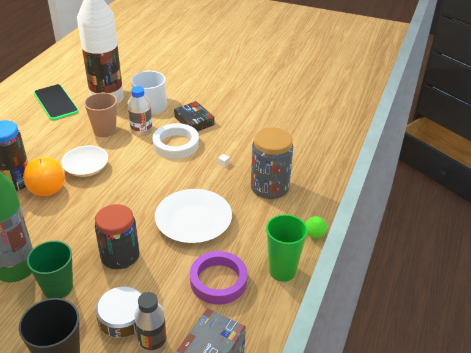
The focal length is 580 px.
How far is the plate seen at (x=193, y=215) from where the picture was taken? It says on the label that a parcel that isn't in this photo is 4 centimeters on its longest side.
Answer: approximately 118.6 centimeters
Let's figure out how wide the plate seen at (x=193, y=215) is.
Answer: approximately 15.3 centimeters
